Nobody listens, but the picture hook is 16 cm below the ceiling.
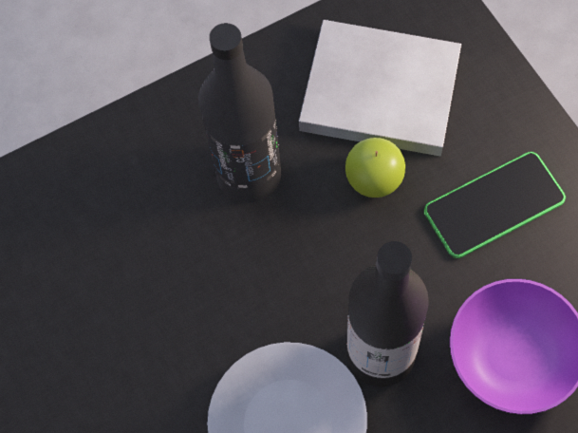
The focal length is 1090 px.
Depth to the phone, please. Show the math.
Real size ≈ 15.6 cm
Opposite edges: (437, 234), (551, 174)
Size in pixels = √((551 - 437)² + (234 - 174)²) = 129 px
Depth = focal length × real size / size in pixels = 1090 × 15.6 / 129 = 131.8 cm
